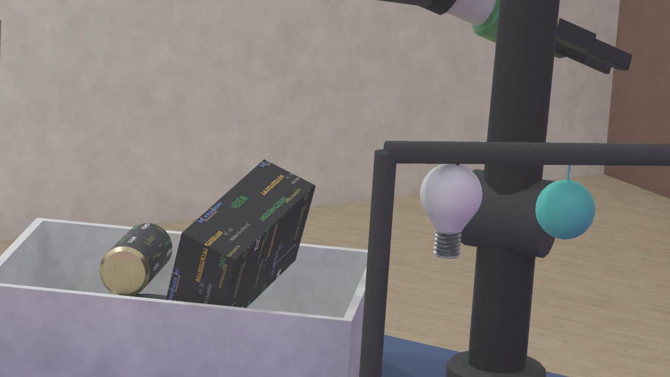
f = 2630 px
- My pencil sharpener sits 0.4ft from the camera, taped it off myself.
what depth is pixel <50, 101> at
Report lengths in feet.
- 20.7ft
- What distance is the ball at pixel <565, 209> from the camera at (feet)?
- 8.1ft
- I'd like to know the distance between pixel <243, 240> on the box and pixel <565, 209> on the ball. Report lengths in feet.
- 1.1ft
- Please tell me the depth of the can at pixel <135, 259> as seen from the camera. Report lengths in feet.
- 8.9ft
